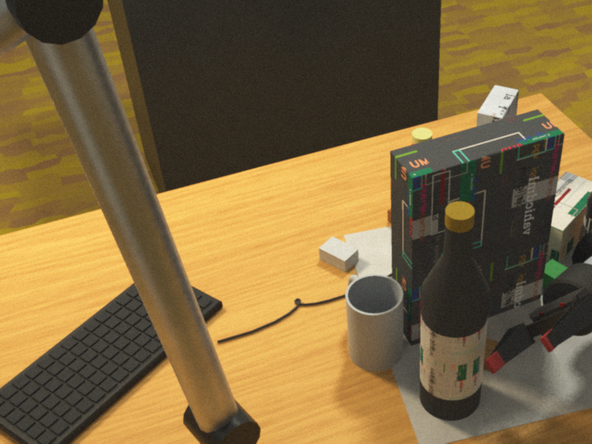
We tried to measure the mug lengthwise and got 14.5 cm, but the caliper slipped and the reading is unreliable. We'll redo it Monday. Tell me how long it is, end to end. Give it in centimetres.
12.4 cm
